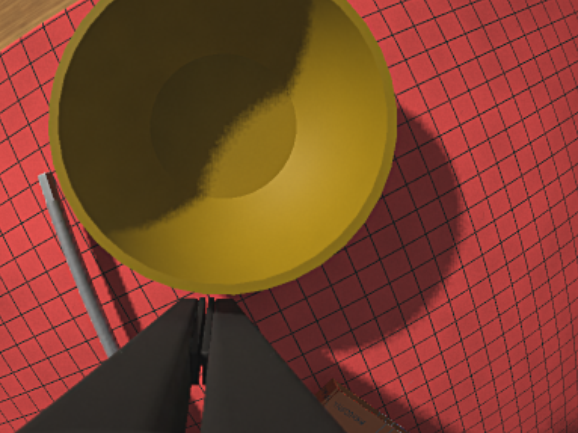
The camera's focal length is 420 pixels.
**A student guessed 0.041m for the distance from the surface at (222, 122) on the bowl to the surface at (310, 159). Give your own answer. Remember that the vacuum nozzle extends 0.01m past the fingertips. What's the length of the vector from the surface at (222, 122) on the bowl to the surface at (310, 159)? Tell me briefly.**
Around 0.032m.

